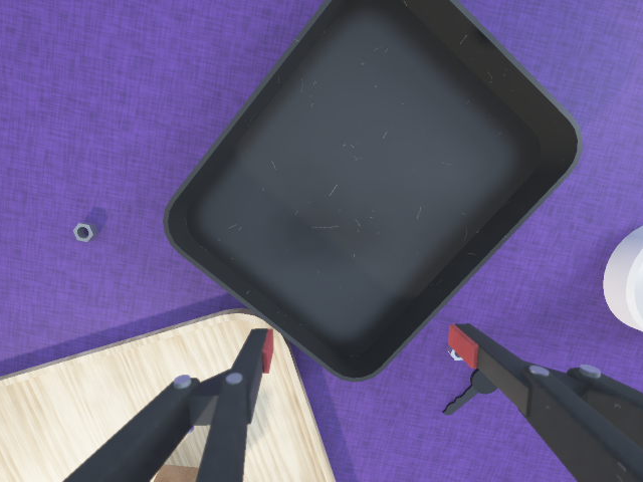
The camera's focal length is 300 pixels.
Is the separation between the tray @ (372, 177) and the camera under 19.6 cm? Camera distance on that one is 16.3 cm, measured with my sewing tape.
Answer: yes
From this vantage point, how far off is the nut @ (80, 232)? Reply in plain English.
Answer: Seen from the camera, the nut @ (80, 232) lies at a depth of 15.8 cm.
